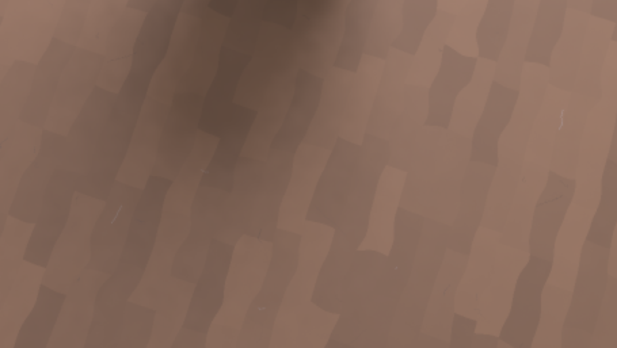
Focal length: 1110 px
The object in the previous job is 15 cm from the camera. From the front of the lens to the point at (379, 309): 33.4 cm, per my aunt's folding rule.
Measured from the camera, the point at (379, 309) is 33.4 cm away.
